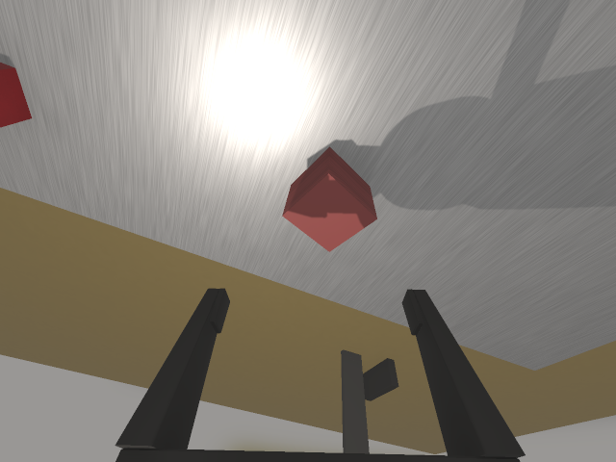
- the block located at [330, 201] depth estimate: 169 mm
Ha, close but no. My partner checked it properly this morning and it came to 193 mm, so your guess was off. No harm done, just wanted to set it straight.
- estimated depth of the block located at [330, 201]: 193 mm
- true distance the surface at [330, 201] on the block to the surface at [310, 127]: 69 mm
